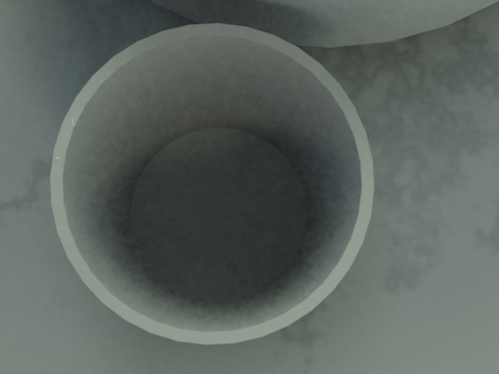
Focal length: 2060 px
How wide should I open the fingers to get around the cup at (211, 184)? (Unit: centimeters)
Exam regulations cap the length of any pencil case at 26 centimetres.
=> Approximately 7.8 centimetres.
